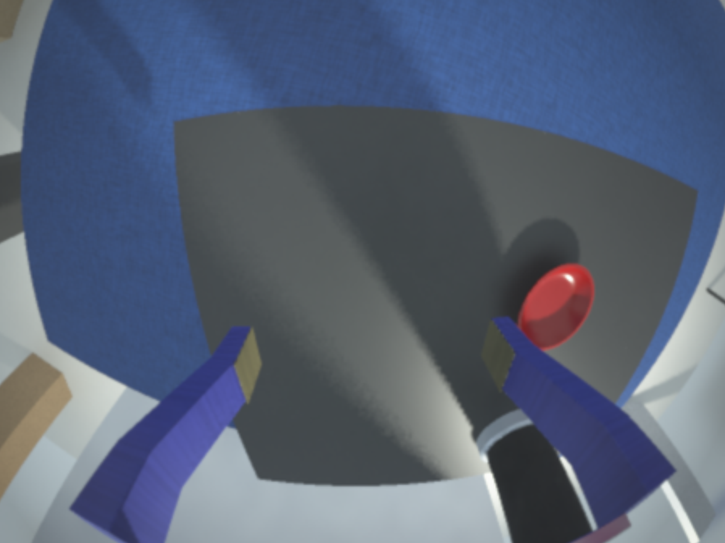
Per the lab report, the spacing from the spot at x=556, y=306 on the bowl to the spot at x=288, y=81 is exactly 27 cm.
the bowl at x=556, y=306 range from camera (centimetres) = 22.3
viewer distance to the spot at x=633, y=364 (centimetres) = 27.9
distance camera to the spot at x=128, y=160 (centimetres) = 16.3
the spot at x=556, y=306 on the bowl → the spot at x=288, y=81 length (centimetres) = 27
